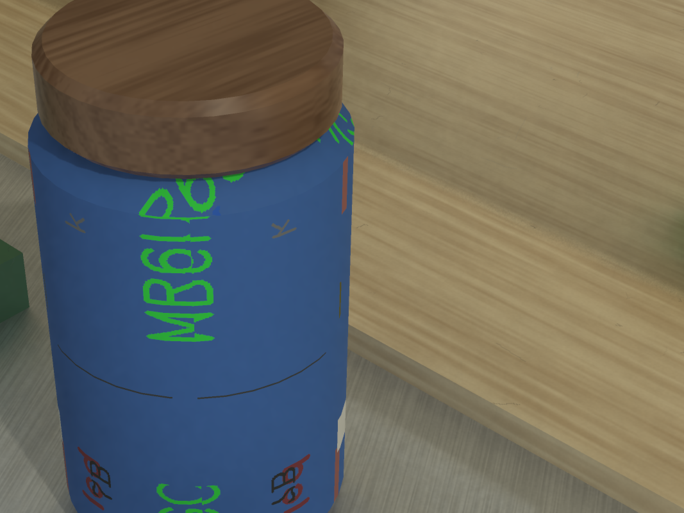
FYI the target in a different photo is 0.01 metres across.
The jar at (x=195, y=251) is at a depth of 0.25 metres.
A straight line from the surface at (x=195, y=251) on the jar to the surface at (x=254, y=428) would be 0.04 metres long.
